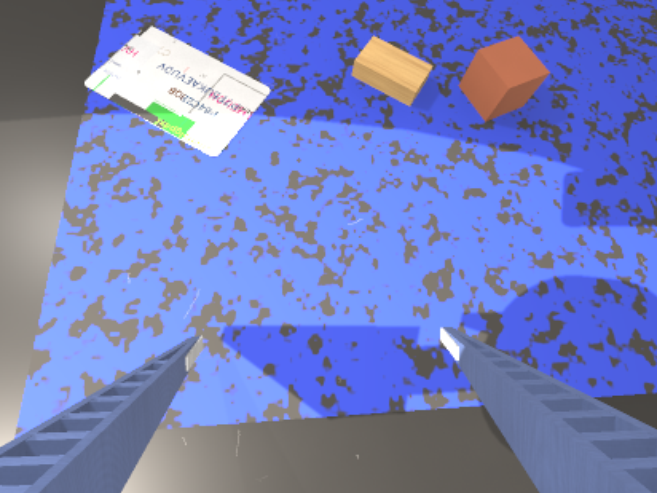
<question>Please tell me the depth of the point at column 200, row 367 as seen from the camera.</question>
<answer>17.9cm.</answer>
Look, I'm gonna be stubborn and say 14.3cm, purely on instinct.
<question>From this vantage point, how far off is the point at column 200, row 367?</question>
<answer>17.9cm.</answer>
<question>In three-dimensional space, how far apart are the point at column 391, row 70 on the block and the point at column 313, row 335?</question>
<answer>14.9cm.</answer>
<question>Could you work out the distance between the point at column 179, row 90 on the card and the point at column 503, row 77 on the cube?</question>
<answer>17.4cm.</answer>
